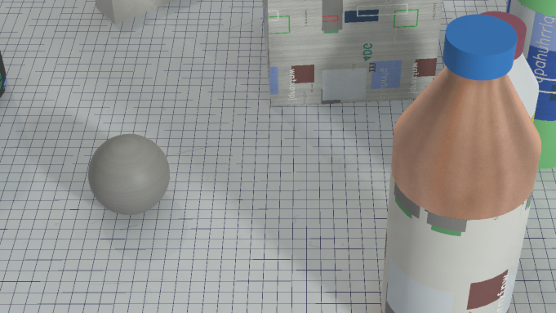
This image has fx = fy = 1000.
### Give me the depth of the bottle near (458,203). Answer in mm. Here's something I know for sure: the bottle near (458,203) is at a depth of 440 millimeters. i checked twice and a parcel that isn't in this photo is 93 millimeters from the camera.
440 millimeters

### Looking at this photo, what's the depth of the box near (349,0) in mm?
633 millimeters

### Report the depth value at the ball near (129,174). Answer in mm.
581 millimeters

